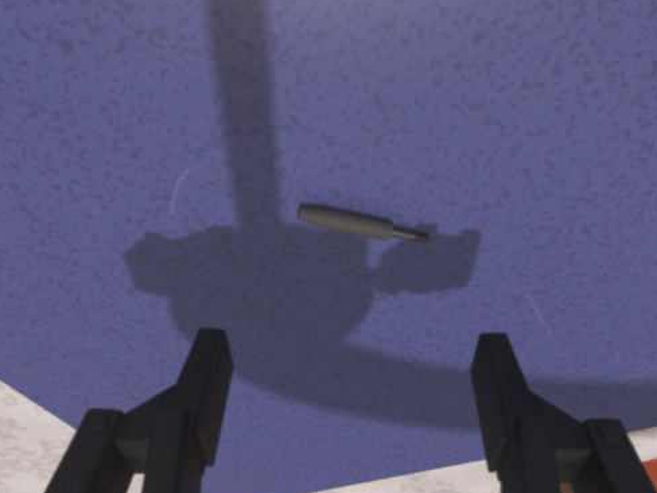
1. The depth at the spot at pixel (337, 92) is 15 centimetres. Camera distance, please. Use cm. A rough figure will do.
15
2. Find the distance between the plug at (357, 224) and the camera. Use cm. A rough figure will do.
17
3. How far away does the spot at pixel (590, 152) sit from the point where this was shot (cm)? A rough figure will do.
16
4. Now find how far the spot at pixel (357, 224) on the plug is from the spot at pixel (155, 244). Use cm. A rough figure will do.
7
